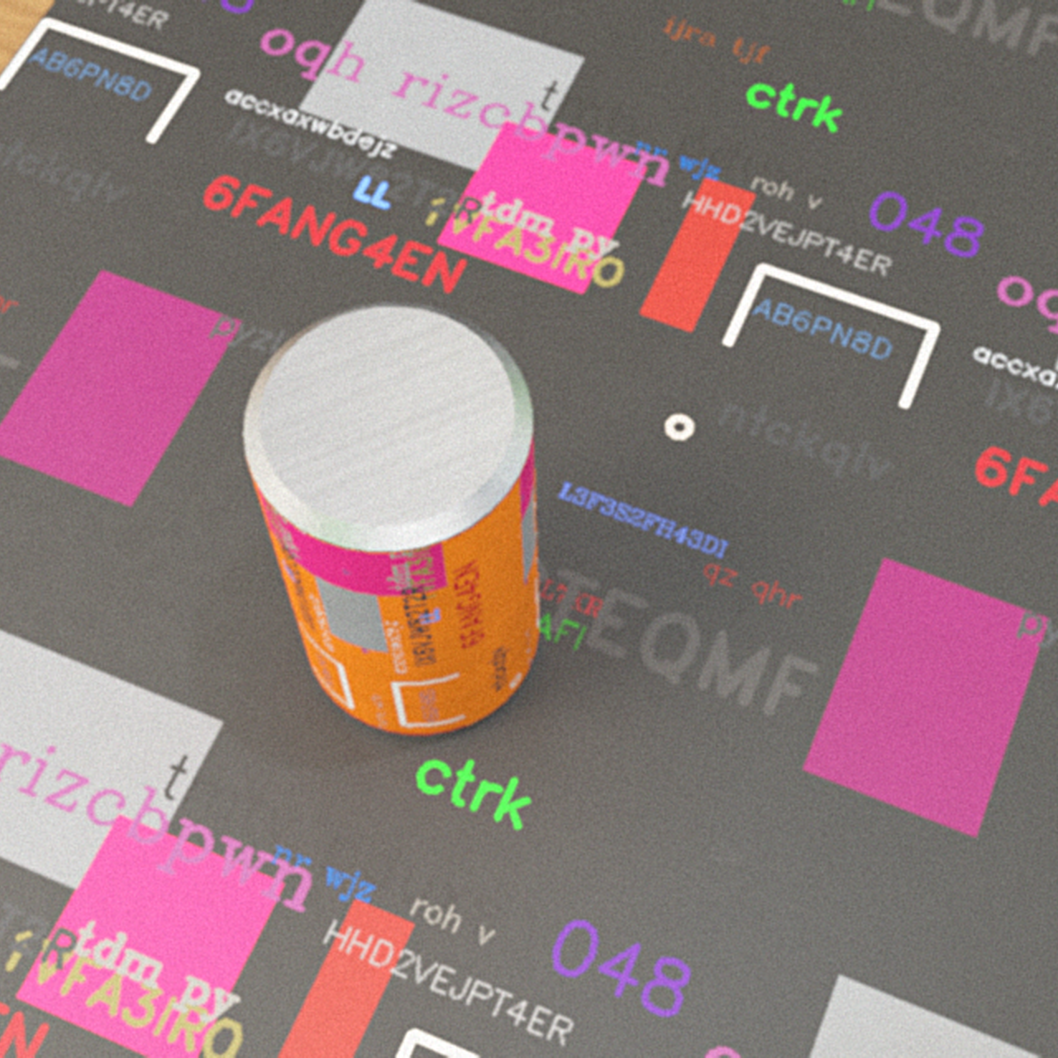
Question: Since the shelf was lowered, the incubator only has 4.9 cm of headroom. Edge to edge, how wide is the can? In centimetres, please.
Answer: 6.3 cm

